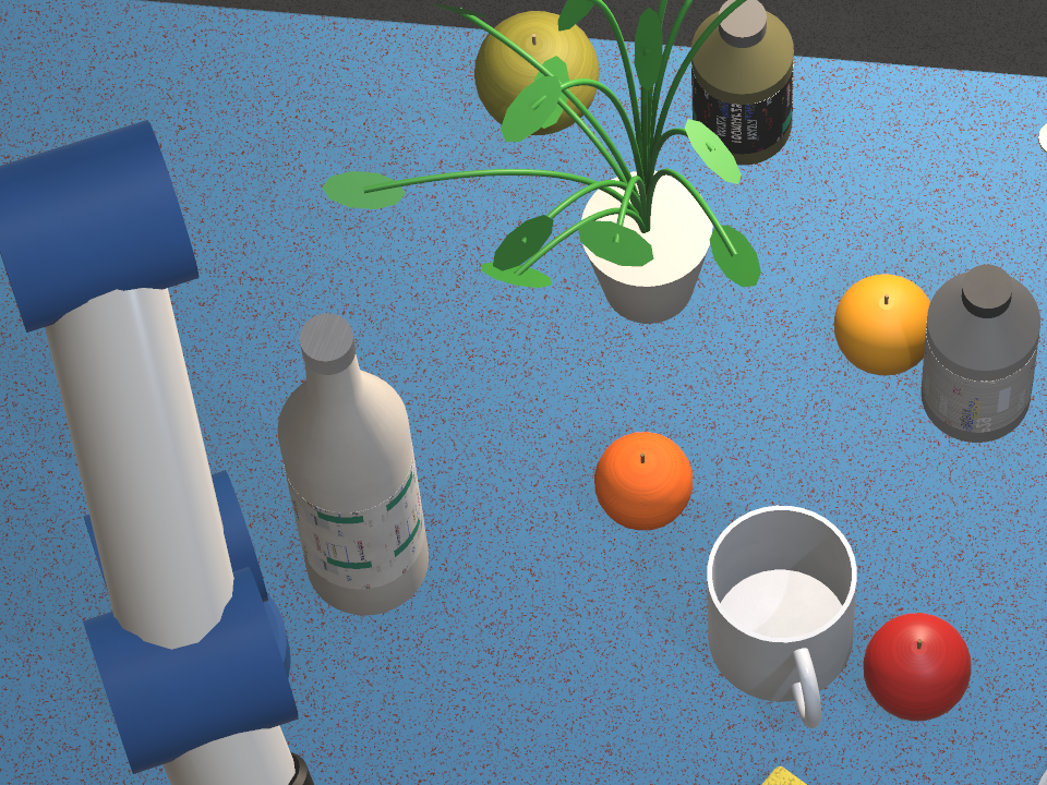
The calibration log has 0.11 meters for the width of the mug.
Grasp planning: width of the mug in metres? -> 0.11
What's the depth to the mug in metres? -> 3.4
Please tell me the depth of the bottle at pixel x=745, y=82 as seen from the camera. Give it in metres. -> 3.47
